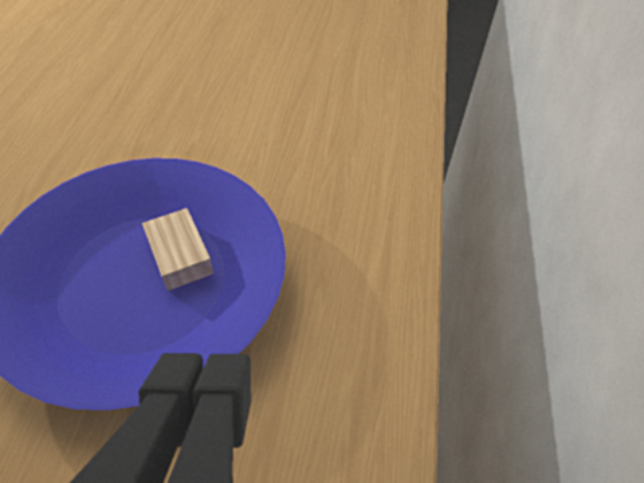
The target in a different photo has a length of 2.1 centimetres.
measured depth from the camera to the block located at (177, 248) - 32.8 centimetres.
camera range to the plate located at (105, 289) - 32.7 centimetres.
